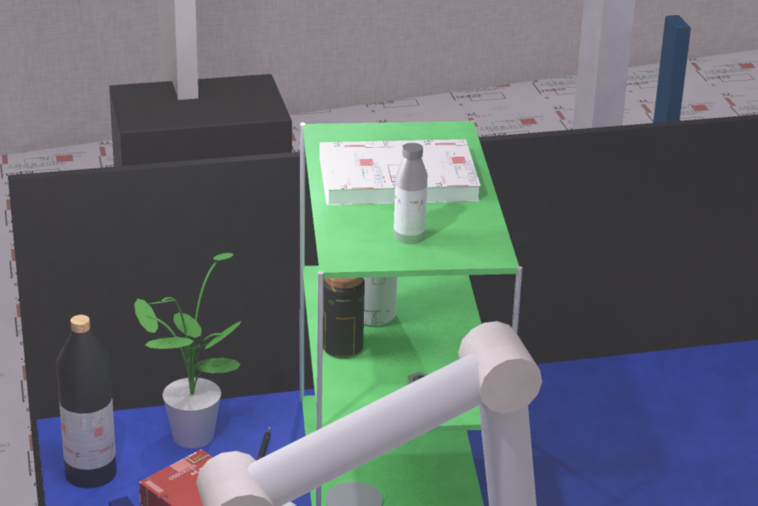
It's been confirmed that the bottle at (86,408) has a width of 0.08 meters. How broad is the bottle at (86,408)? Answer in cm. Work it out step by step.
Actual size ≈ 8.0 cm (your figure)
There's nothing to calculate: the width is 8.0 cm.
